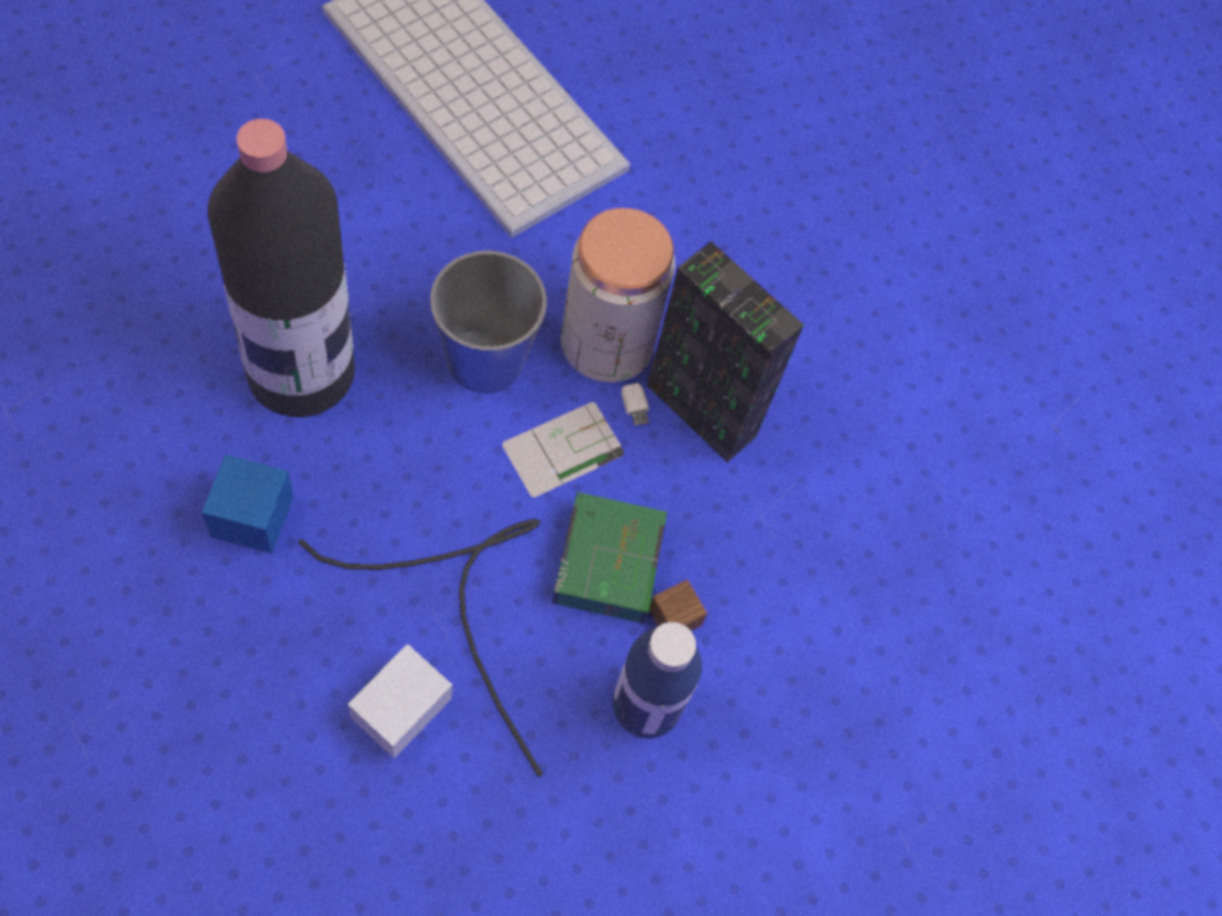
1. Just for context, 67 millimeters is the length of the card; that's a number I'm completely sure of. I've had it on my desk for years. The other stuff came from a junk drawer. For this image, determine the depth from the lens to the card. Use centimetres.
~96.1 cm
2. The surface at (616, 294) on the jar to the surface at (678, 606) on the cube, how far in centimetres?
~18.8 cm
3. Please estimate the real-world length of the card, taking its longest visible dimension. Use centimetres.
6.7 cm
